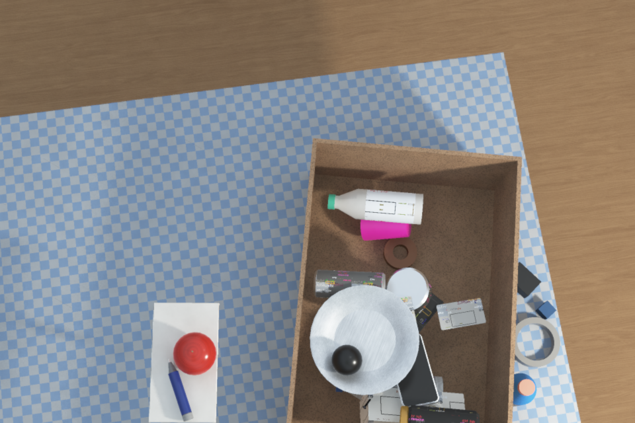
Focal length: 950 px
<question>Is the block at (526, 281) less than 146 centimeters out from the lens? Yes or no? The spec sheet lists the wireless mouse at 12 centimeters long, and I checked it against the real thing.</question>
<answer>no</answer>
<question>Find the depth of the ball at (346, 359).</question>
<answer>172 centimeters</answer>
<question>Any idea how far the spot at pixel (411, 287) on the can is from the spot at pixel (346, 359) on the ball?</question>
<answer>20 centimeters</answer>
